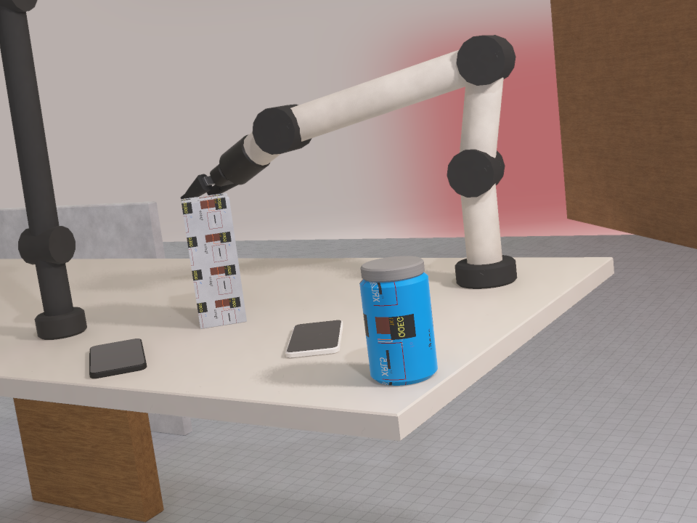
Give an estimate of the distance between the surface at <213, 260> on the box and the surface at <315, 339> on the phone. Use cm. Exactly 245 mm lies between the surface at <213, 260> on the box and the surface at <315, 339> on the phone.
24.5 cm.
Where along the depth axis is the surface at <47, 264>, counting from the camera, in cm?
149.3 cm.
